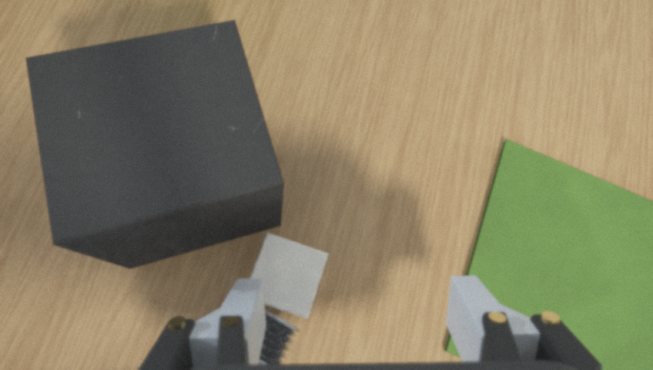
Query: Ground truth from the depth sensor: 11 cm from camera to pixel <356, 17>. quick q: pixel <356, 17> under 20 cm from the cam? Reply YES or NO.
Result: YES
